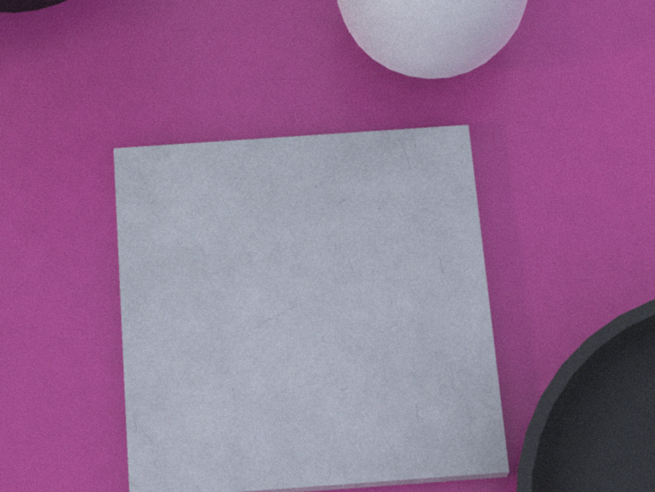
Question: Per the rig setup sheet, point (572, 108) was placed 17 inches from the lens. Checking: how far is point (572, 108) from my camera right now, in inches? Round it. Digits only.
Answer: 17

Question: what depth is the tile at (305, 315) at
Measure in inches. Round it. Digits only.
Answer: 16

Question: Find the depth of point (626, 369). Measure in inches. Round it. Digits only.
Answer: 16

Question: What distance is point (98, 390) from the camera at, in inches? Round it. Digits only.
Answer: 16

